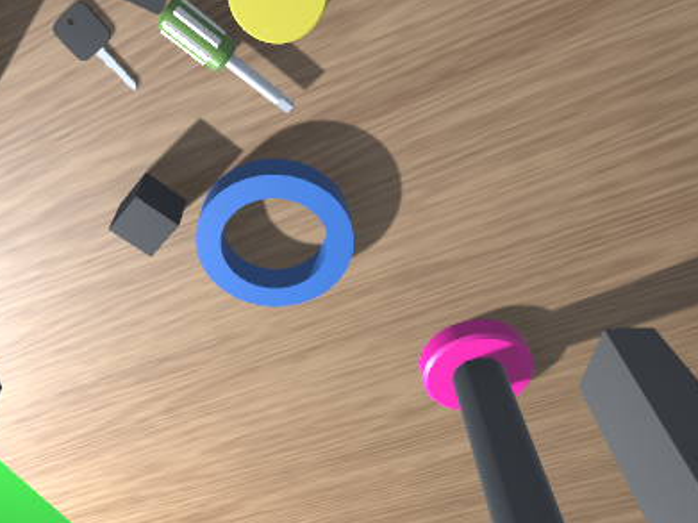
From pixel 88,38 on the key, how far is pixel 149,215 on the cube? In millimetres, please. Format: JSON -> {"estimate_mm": 114}
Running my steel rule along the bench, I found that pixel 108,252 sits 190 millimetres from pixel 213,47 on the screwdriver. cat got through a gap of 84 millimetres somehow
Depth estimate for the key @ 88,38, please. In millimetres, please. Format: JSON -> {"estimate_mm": 362}
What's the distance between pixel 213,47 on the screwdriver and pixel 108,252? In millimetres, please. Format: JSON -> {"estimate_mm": 190}
